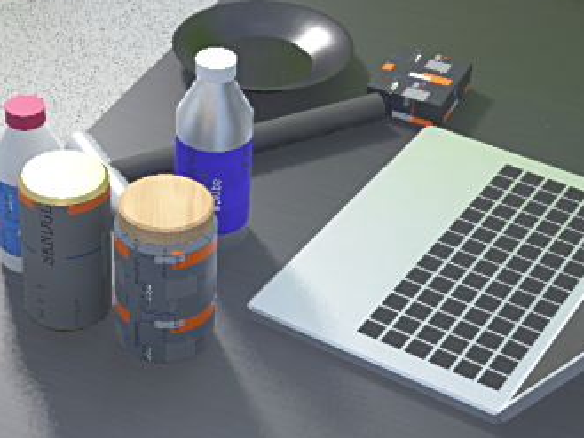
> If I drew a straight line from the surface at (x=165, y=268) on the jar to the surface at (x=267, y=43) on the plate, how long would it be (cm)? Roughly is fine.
Approximately 48 centimeters.
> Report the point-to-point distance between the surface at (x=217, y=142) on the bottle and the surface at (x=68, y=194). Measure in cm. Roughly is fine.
I'd say 14 centimeters.
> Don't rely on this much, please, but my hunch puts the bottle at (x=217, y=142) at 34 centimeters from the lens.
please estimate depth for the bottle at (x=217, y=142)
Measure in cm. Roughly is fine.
It's 113 centimeters away.
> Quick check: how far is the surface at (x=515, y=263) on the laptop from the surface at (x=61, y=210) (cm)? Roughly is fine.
Estimated: 36 centimeters.
